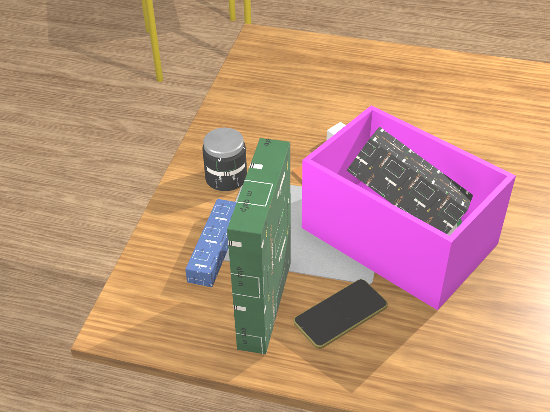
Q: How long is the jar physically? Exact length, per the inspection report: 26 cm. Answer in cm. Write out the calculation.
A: Physical span = 26.0 cm (your figure)
Answer: 26.0 cm
